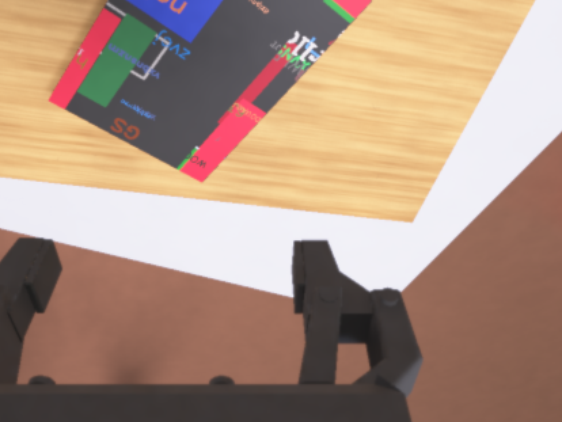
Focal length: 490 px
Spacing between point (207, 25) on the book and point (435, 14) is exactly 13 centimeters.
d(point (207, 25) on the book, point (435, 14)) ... 13 centimeters
